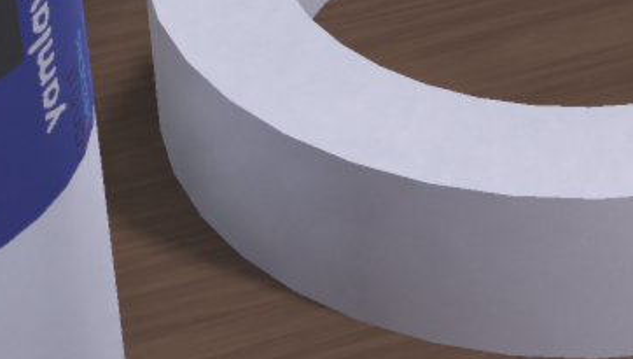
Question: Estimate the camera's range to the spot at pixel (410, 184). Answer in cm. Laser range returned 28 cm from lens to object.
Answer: 28 cm

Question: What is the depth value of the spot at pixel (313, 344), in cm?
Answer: approximately 29.4 cm

